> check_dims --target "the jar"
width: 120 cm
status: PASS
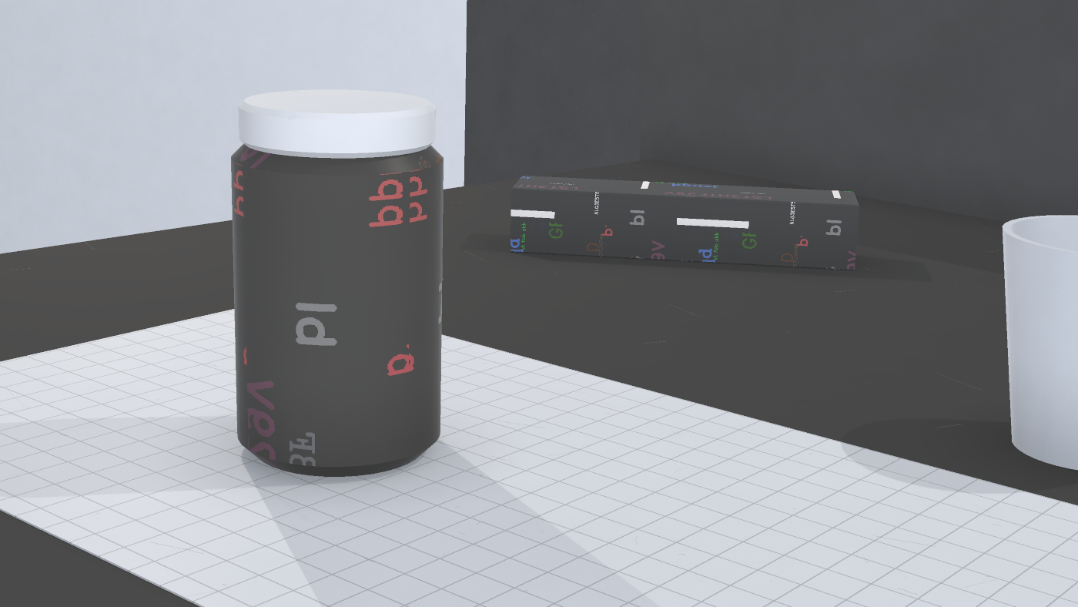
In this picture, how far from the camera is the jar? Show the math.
120 cm can't be right, so I'll go by the picture.
Actual size ≈ 7.2 cm
Endpoints: (234, 283), (441, 283)
Apparent size = 441 − 234 = 207 px
Focal length ≈ 1560 px
Distance = focal length × actual size ÷ apparent size = 1560 × 7.2 ÷ 207 = 54.3 cm
